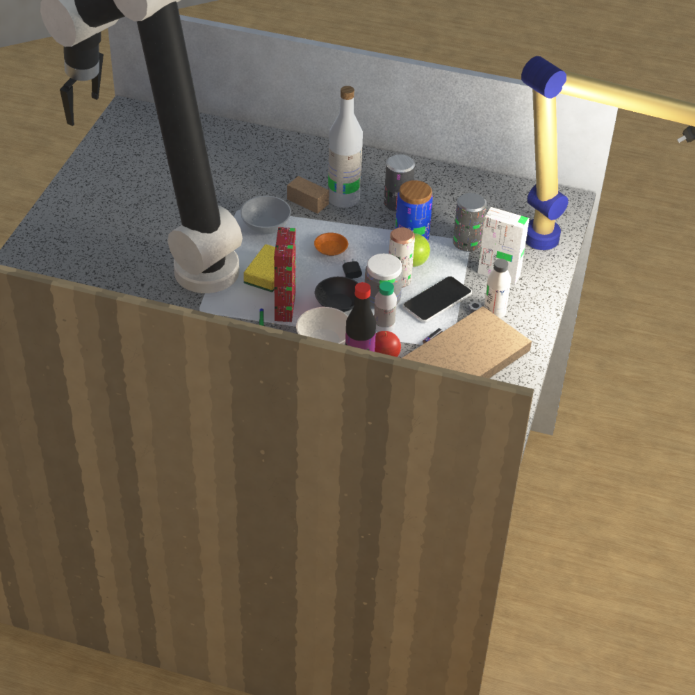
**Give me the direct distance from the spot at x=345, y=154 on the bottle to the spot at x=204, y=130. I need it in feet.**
1.6 feet.

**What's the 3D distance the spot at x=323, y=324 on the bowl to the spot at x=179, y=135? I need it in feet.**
1.6 feet.

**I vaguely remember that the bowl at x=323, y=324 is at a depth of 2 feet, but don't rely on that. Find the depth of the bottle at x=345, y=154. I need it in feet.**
10.3 feet.

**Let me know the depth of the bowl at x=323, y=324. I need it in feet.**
9.6 feet.

